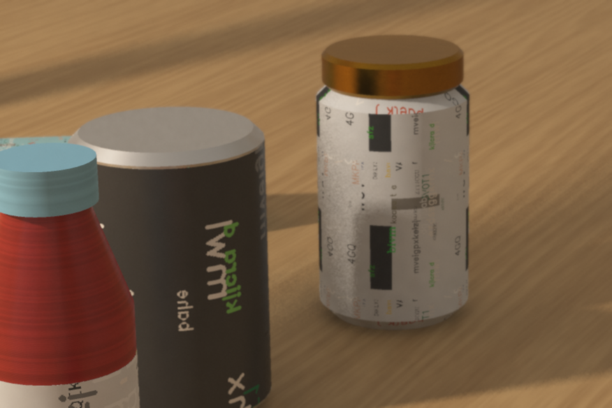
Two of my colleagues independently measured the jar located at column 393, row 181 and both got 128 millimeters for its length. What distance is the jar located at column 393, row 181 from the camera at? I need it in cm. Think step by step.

True size = 12.8 cm (as stated)
Edge pixels: (393, 34), (393, 329)
Size in pixels = 329 - 34 = 295 px
Focal length ≈ 1860 px
Distance from the camera = focal length * true size / size in pixels = 1860 * 12.8 / 295 = 80.7 cm
